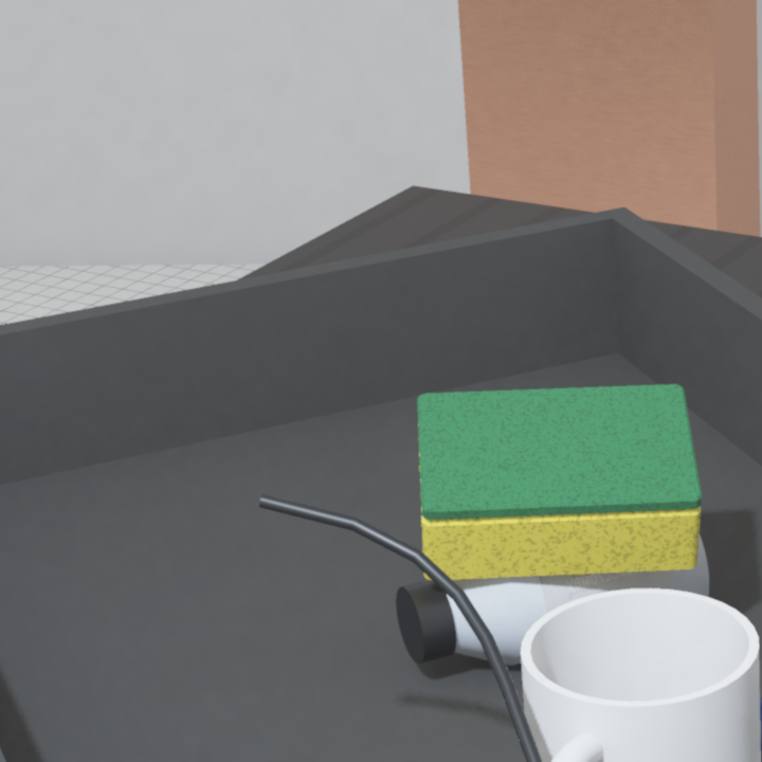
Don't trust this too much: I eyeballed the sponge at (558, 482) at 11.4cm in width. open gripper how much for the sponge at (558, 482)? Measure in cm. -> 10.3
